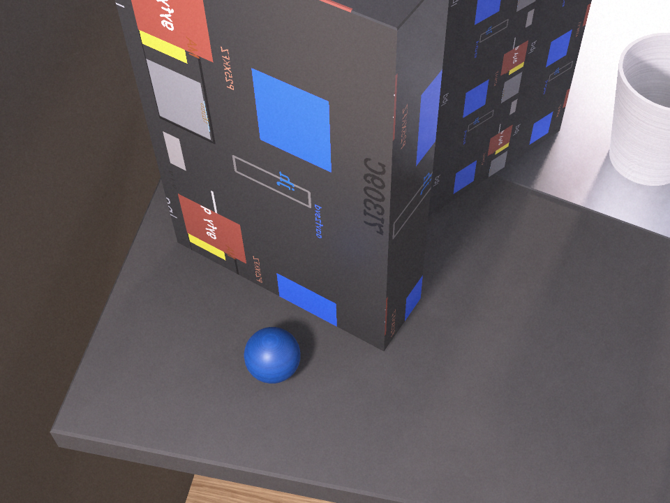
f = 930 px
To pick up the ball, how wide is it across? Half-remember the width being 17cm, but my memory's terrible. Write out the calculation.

Distance ≈ 64.4 cm
Edges: (244, 355), (299, 355)
Size in pixels = 299 - 244 = 55 px
True size = distance · size in pixels / focal length = 64.4 · 55 / 930 = 3.8 cm
